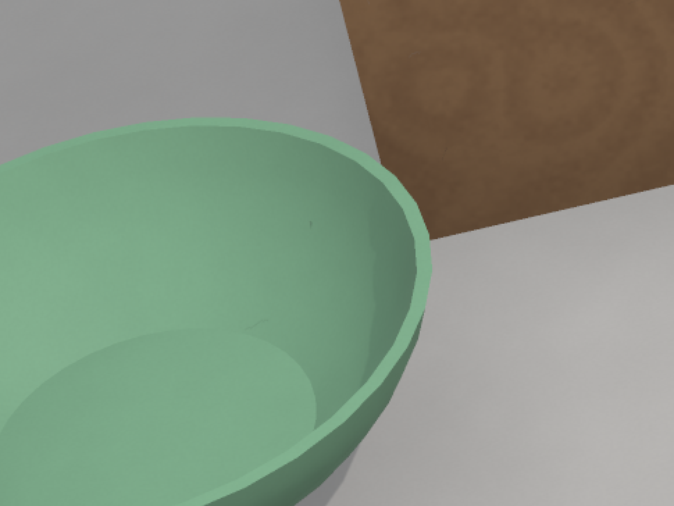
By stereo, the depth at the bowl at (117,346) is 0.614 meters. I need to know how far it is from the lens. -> The camera is 0.614 meters from the bowl at (117,346).
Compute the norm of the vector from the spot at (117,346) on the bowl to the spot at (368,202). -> It comes to 0.066 meters.
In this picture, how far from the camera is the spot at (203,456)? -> 0.58 meters.
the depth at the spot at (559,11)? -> That's 0.595 meters.
